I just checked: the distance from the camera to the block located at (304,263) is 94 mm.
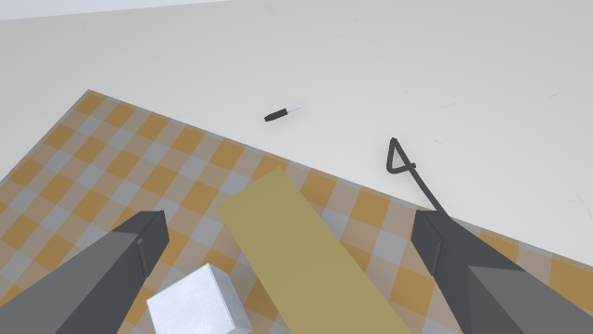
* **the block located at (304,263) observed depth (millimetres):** 94
